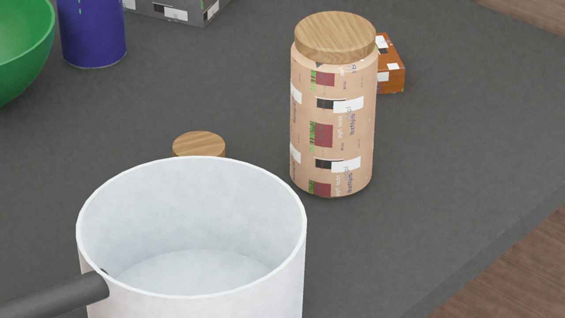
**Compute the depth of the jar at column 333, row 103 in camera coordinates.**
I'd say 104.7 centimetres.

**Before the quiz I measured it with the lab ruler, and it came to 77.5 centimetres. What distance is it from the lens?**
77.5 centimetres.

